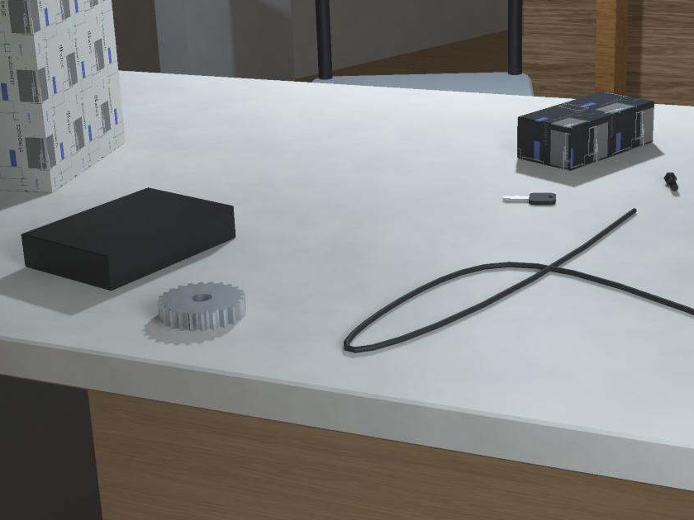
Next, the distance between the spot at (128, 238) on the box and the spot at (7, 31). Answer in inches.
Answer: 10.8 inches
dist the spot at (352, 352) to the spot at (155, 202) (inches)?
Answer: 11.5 inches
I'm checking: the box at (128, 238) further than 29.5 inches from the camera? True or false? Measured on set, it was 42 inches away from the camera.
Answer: true
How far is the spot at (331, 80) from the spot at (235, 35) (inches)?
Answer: 32.1 inches
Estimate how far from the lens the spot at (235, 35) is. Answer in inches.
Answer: 143.3 inches
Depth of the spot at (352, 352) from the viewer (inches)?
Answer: 36.3 inches
